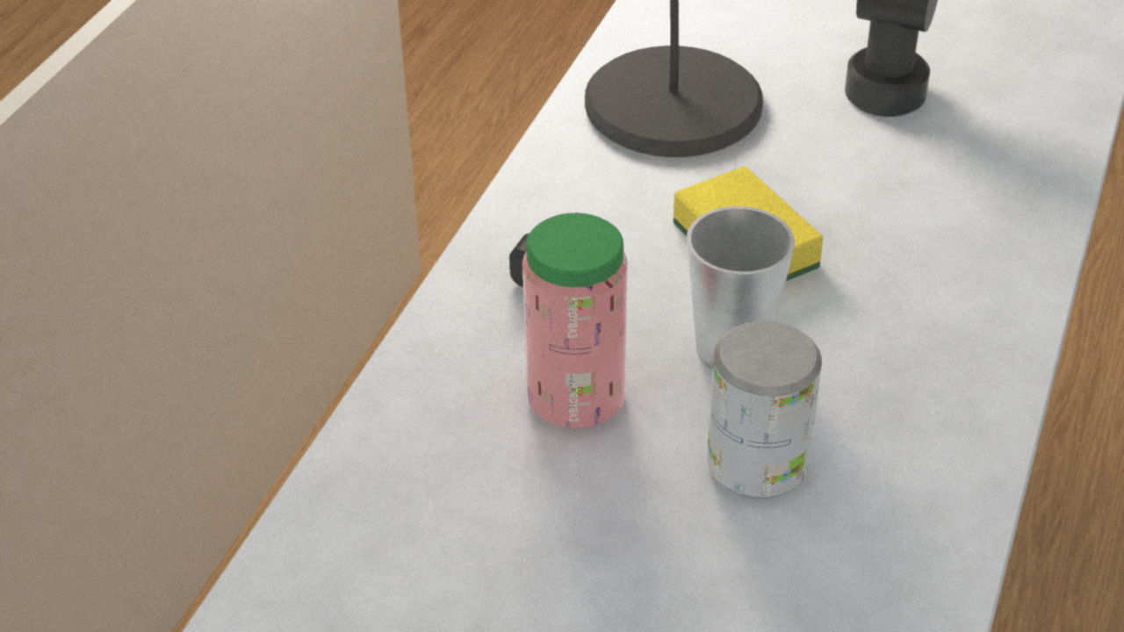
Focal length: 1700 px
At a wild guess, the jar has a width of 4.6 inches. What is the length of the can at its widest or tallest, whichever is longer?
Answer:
about 5 inches
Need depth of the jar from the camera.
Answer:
about 46.7 inches
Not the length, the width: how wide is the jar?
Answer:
about 2.8 inches
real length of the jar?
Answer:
about 6.4 inches
